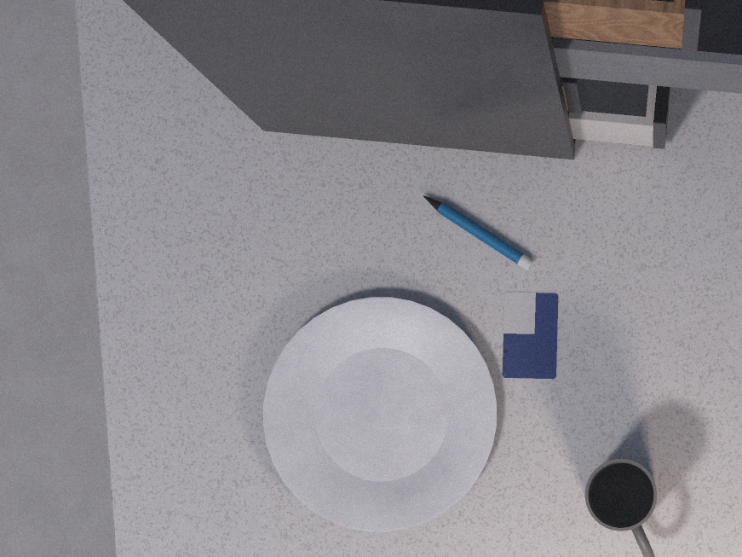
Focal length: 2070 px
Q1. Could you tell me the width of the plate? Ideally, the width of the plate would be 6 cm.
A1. 23 cm

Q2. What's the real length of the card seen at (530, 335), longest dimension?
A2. 9 cm

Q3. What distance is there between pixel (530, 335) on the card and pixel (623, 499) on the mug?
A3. 19 cm

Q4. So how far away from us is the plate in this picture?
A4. 206 cm

